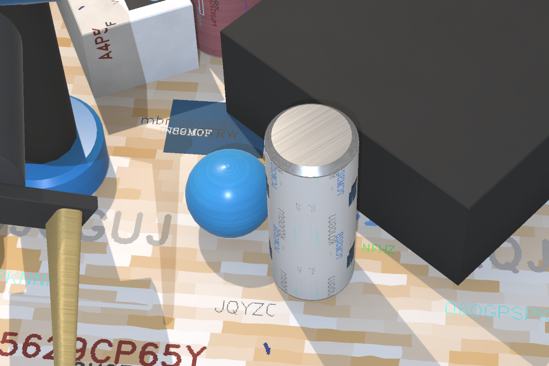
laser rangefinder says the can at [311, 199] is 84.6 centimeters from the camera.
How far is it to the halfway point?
That comes to 42.3 centimeters.
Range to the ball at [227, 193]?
93.1 centimeters from the camera.
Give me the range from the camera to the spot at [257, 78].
It's 98 centimeters away.
